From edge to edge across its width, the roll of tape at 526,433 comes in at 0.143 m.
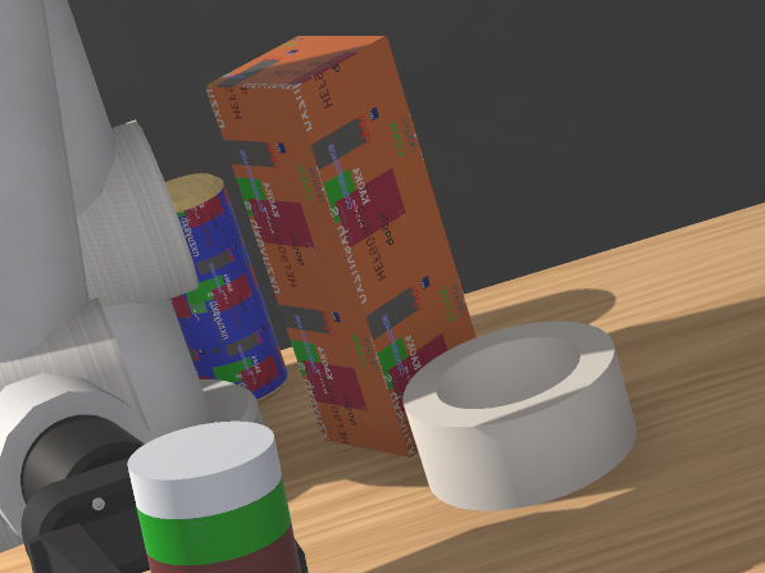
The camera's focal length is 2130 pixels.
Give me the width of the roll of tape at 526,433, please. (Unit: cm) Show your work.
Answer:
Physical span = 14.3 cm (as stated)
So the width is 14.3 cm.
